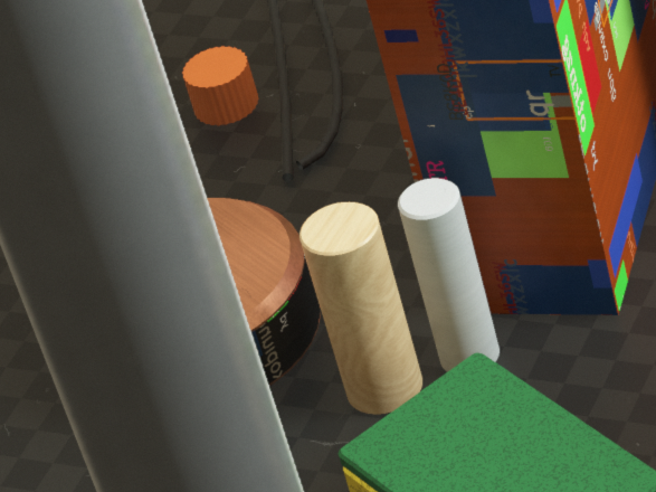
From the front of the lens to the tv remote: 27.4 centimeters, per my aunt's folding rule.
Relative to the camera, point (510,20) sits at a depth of 101.4 centimeters.
